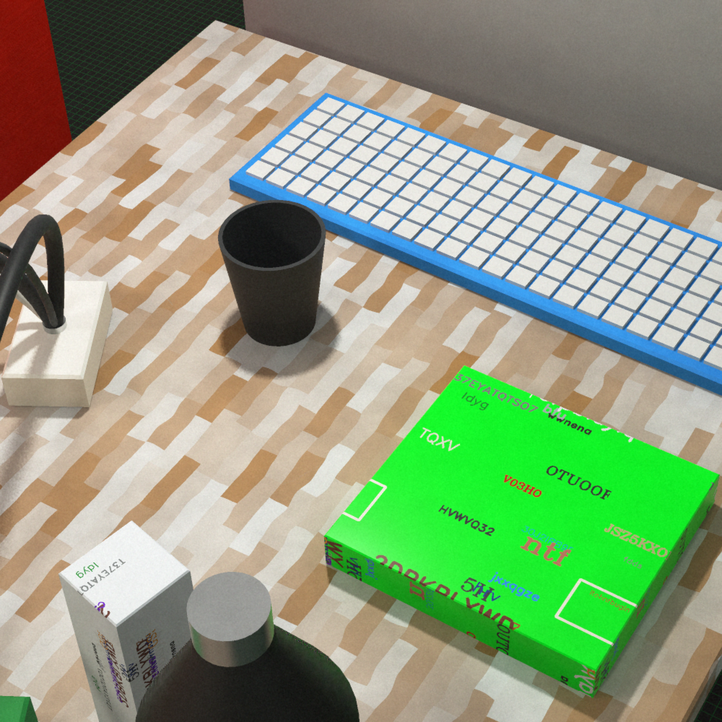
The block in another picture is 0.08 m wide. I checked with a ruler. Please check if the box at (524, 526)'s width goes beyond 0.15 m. yes
